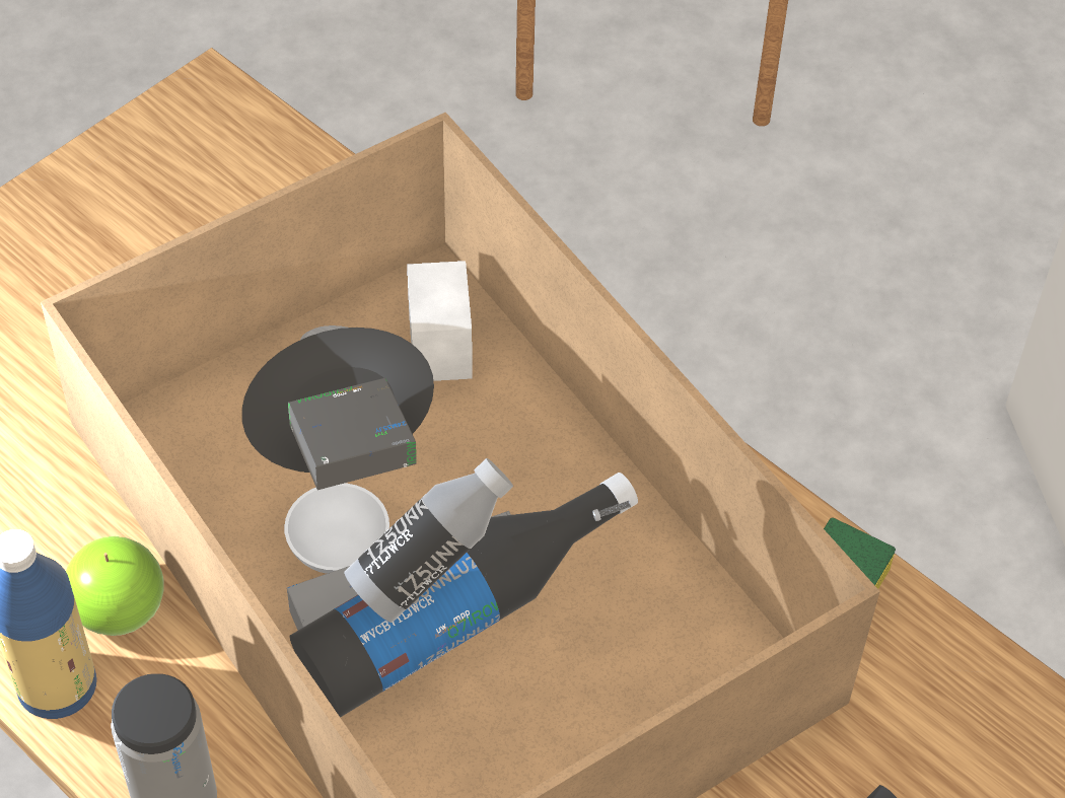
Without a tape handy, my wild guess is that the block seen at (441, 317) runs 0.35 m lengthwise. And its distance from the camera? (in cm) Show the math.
Real size ~ 10.5 cm
Endpoints: (436, 263), (443, 379)
Size in pixels = sqrt((443 - 436)**2 + (379 - 263)**2) = 116 px
Focal length ~ 2140 px
Depth = focal length * real size / size in pixels = 2140 * 10.5 / 116 = 193.7 cm
